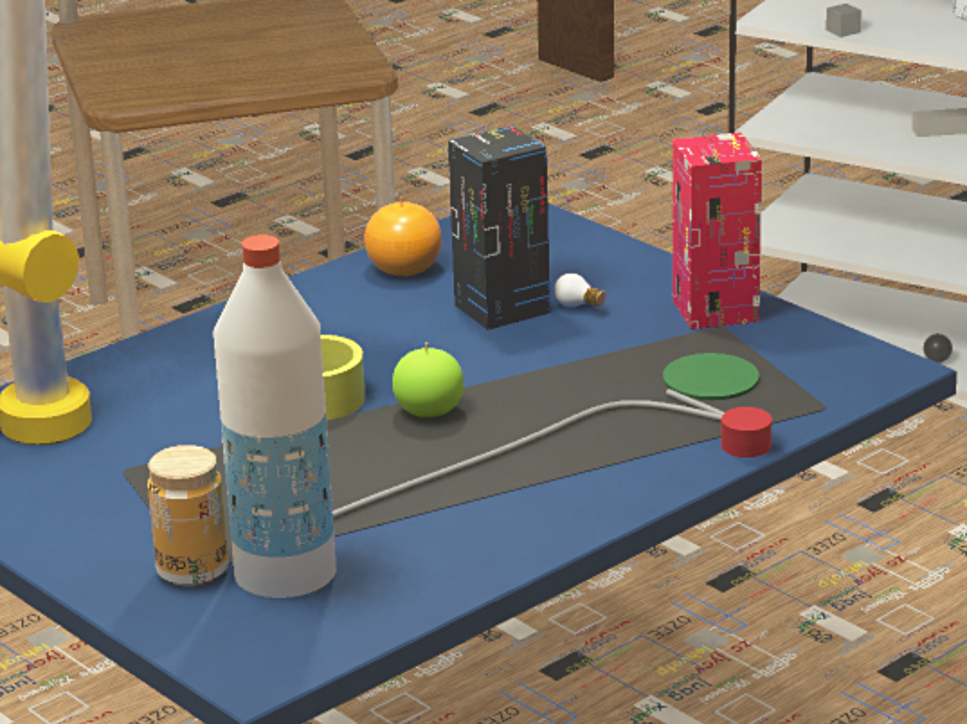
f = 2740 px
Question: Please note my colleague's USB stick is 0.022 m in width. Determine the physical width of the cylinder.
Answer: 0.04 m

